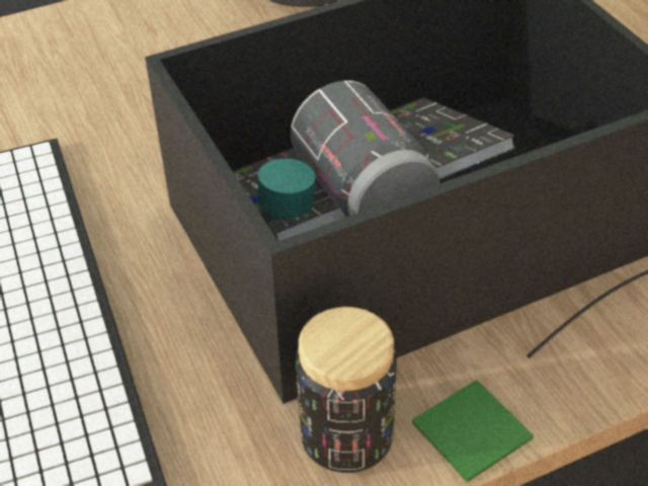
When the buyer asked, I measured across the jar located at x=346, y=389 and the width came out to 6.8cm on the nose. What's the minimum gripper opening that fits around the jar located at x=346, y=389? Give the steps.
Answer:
Real span: about 6.8 cm, as given
No estimate is needed, so the answer is 6.8 cm.
